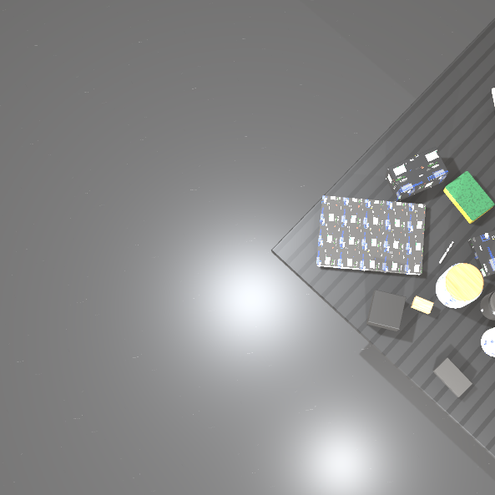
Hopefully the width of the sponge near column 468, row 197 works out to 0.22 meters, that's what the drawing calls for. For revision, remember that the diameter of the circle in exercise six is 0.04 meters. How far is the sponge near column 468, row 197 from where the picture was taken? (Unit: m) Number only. 1.63
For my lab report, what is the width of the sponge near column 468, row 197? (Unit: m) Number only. 0.1
